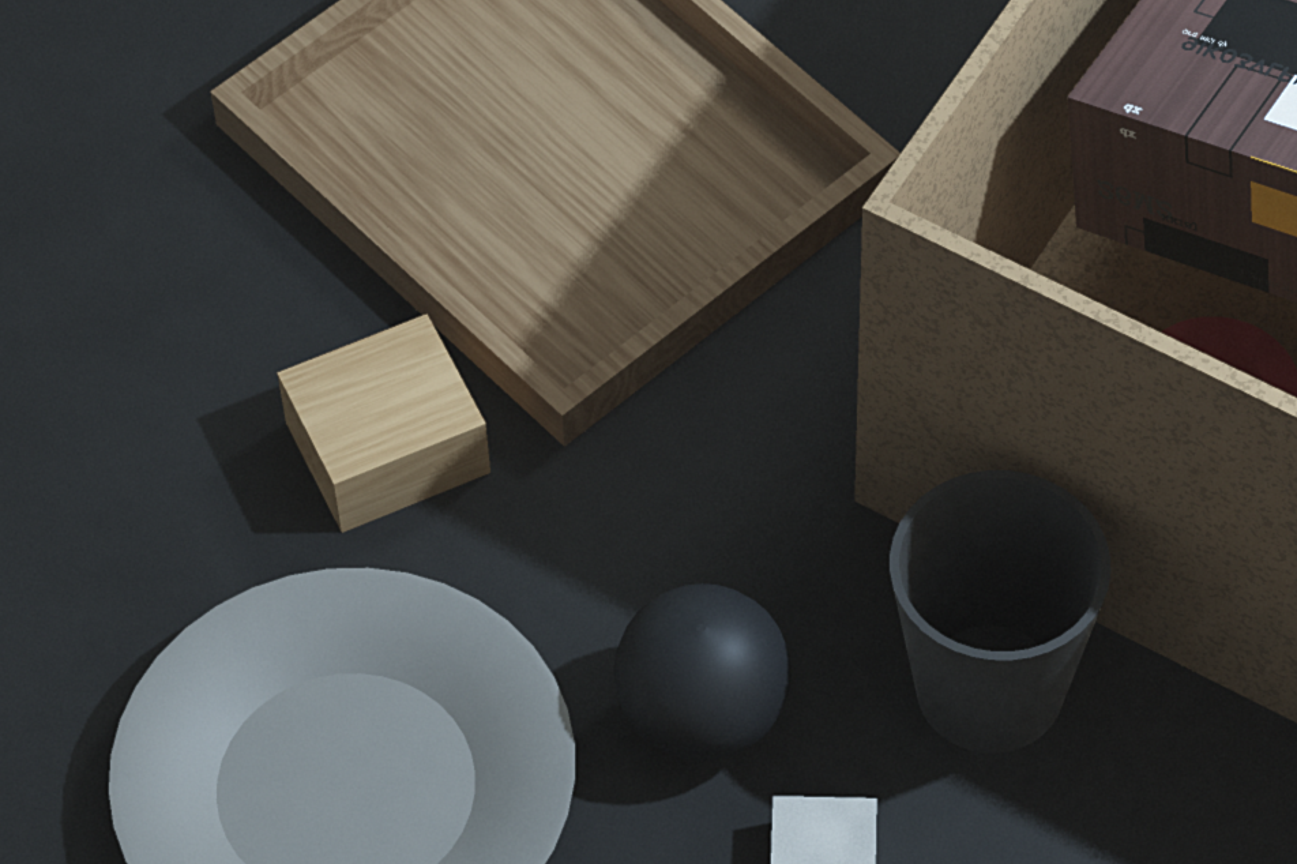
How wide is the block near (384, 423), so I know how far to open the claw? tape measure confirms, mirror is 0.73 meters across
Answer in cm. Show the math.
Depth ≈ 148.4 cm
Opposite edges: (302, 455), (467, 389)
Span in pixels = √((467 − 302)² + (455 − 389)²) = 178 px
Focal length ≈ 4470 px
True span = depth × span in pixels ÷ focal length = 148.4 × 178 ÷ 4470 = 5.9 cm
